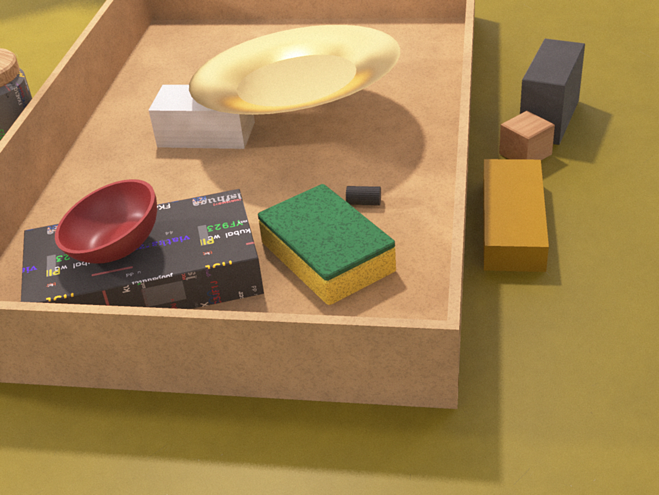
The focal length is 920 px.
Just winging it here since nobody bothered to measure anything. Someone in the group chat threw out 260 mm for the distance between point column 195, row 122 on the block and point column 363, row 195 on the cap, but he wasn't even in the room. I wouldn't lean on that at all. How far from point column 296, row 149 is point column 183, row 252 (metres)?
around 0.213m
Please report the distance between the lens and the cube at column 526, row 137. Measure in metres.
around 0.816m
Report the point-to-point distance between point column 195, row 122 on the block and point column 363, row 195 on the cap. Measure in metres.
around 0.194m
